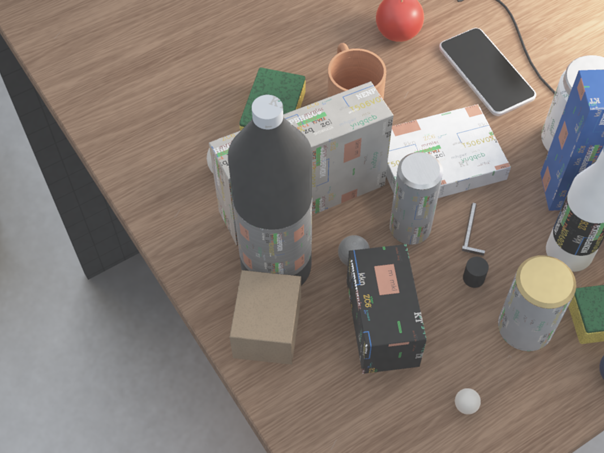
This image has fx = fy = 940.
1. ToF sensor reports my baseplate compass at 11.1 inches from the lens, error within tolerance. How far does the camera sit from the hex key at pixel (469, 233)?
46.8 inches
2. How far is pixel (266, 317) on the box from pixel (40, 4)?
25.7 inches
